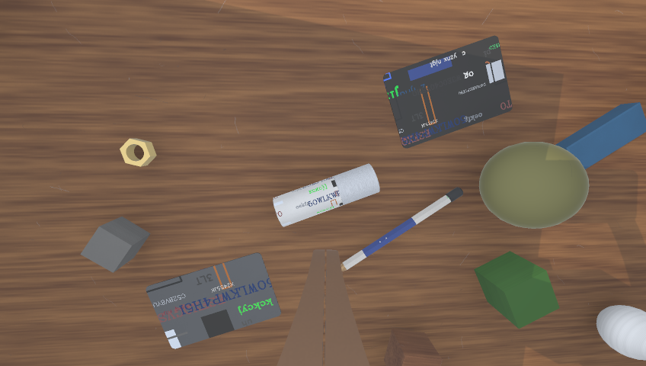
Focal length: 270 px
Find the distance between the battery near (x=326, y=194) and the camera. 176 millimeters
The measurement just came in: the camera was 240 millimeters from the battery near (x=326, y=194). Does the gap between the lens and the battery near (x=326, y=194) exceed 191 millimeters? yes
